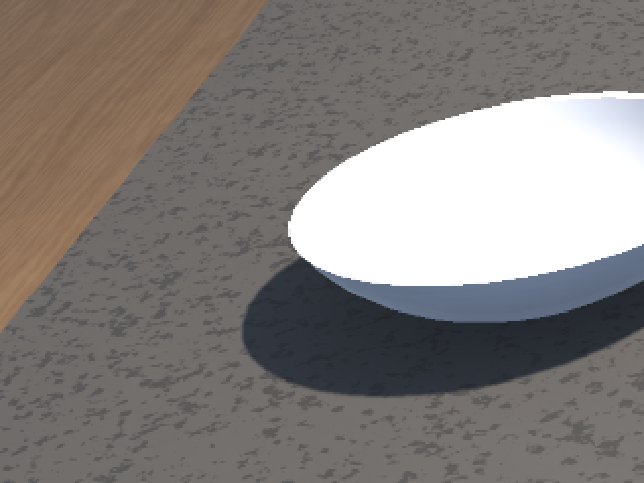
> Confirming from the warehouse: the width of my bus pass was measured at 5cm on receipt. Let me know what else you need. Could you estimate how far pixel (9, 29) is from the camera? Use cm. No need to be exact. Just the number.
371
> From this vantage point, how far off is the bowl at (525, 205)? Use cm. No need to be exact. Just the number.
46
